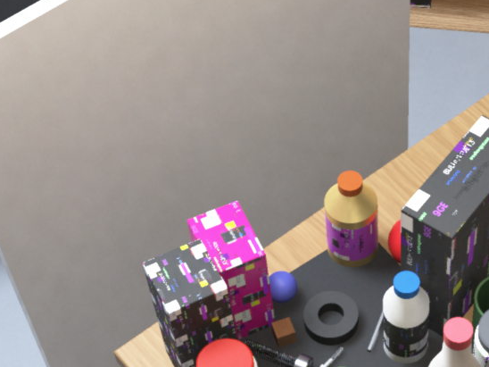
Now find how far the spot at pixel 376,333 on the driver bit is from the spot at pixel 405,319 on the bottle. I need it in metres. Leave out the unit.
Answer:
0.11
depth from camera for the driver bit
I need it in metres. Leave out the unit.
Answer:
1.67
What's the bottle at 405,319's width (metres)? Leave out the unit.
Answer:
0.05
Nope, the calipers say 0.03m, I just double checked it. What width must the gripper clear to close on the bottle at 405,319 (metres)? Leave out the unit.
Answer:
0.03
